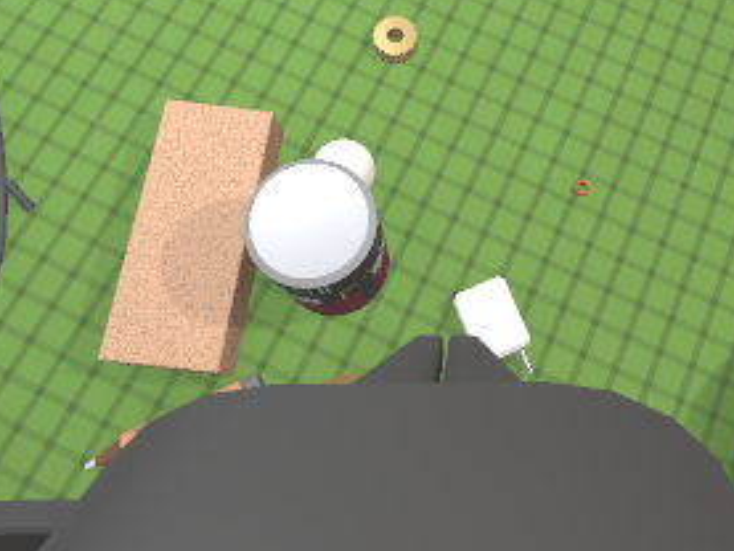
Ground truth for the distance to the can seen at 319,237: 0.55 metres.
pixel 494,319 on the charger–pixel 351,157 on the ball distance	0.18 metres
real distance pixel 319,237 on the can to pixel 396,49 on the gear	0.26 metres
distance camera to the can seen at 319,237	0.55 metres
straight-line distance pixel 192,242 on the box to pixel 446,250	0.21 metres
